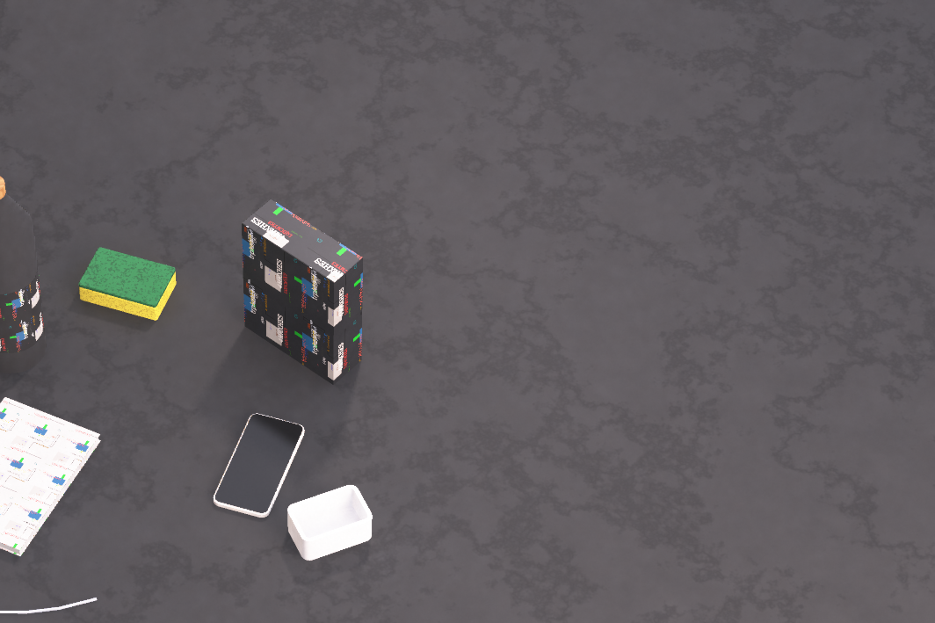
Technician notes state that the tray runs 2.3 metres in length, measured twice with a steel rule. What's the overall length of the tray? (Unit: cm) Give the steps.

2.3 metres can't be right, so I'll go by the picture.
Distance ≈ 363.4 cm
Edges: (291, 535), (368, 509)
Size in pixels = sqrt((368 - 291)^2 + (535 - 509)^2) = 81 px
Focal length ≈ 2940 px
Real size = distance * size in pixels / focal length = 363.4 * 81 / 2940 = 10.0 cm
